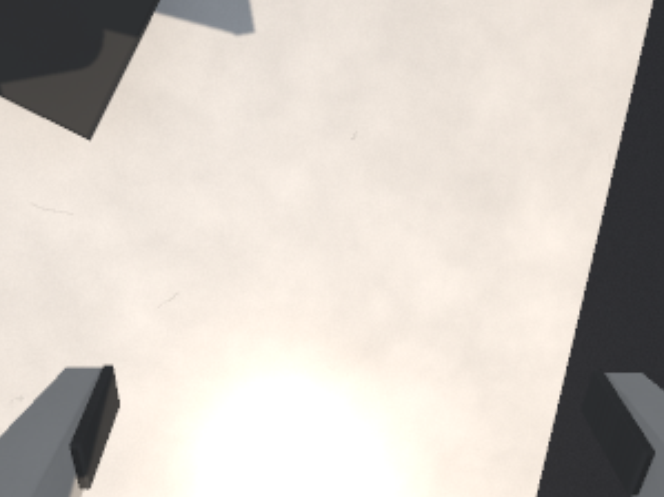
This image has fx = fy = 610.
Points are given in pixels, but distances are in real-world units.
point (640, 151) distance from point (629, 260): 21 cm
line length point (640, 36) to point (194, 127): 20 cm
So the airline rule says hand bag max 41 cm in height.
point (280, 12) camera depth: 22 cm
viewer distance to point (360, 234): 24 cm
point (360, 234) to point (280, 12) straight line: 9 cm
